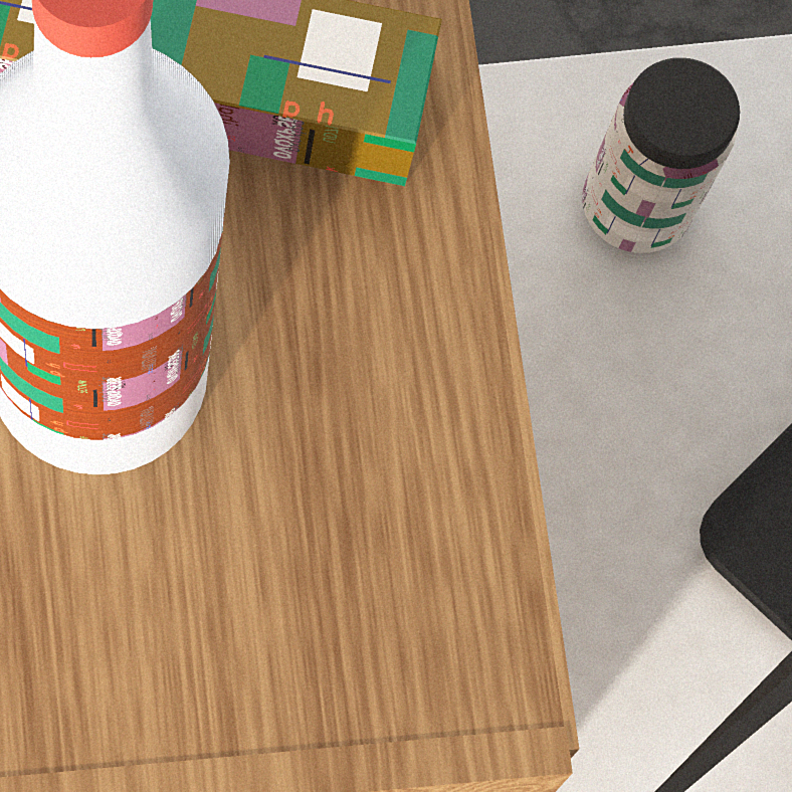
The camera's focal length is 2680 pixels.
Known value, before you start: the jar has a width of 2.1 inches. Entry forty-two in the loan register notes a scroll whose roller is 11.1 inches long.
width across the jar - 2.1 inches
